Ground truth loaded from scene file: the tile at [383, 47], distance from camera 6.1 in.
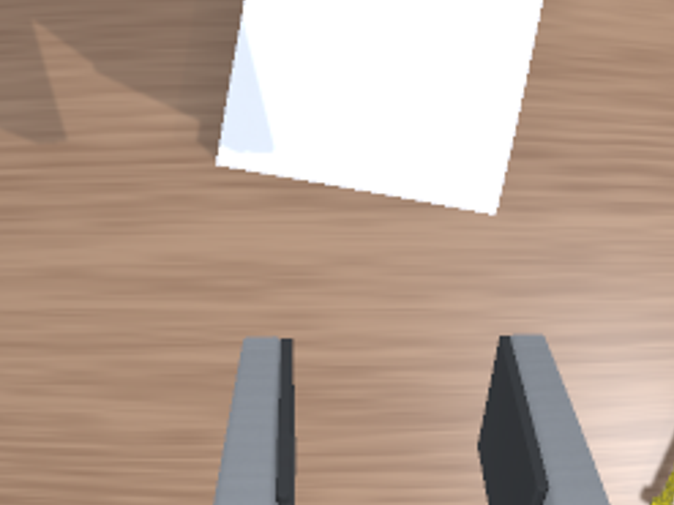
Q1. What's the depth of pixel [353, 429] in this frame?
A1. 7.2 in

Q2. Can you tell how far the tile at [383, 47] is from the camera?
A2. 6.1 in

